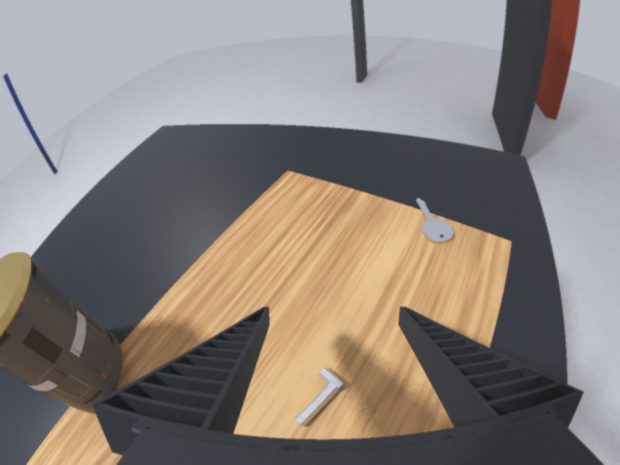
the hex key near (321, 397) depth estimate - 16 cm.
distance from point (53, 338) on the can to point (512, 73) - 183 cm.
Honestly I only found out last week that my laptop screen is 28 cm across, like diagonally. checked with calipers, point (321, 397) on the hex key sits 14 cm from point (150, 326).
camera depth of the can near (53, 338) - 12 cm.
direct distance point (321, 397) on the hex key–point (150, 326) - 14 cm.
